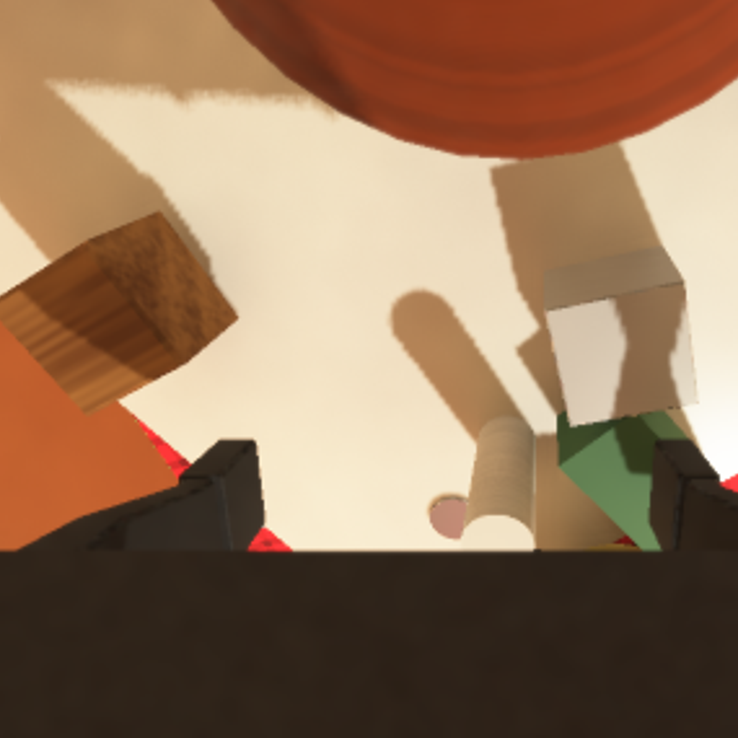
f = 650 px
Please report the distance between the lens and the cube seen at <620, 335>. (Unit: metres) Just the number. 0.153
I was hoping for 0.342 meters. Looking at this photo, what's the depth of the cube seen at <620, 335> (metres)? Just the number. 0.153
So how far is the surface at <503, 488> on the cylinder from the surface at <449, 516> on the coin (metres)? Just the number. 0.06
